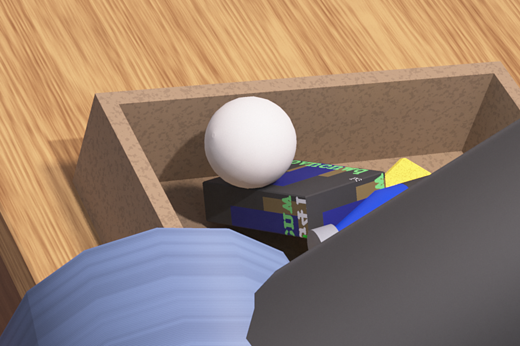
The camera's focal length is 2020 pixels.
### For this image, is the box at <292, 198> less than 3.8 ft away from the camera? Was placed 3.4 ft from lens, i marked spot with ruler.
yes

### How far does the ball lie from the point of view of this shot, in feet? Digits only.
3.4

